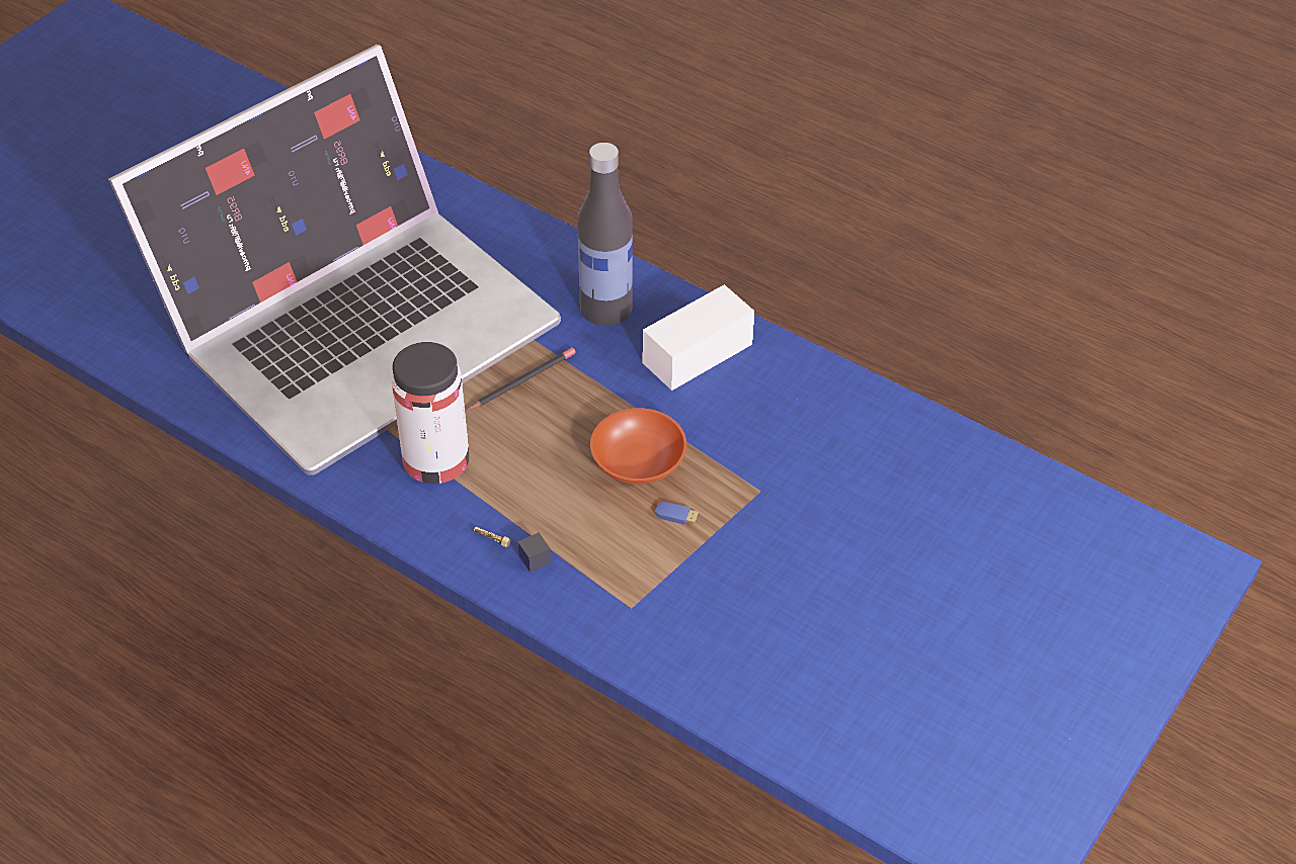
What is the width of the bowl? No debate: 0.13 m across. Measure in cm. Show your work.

Real span: about 13.0 cm (from the question)
No estimate is needed, so the answer is 13.0 cm.
